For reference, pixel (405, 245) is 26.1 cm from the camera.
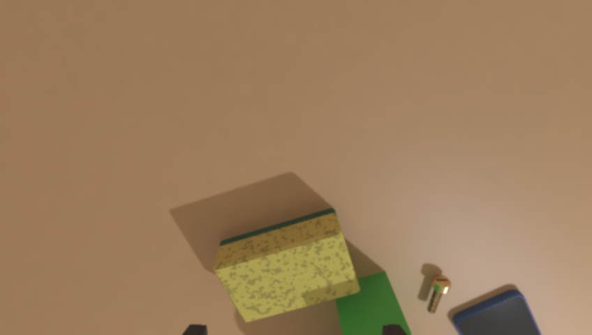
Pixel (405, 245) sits 26.1 cm from the camera.
